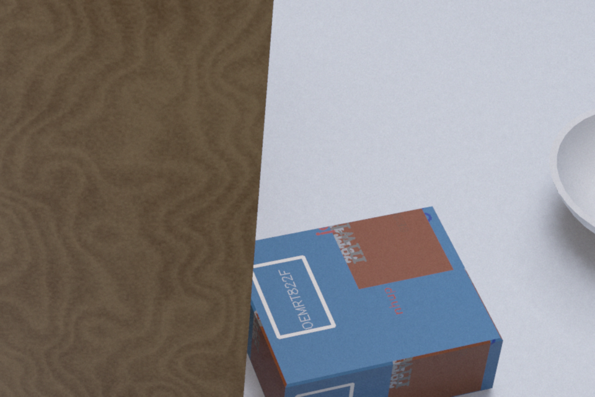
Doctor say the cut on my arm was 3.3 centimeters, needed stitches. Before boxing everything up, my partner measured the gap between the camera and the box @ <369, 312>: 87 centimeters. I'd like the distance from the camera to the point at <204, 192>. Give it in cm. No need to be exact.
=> 50 centimeters
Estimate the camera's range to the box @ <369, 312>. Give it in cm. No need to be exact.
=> 87 centimeters
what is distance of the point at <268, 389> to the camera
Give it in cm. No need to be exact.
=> 87 centimeters
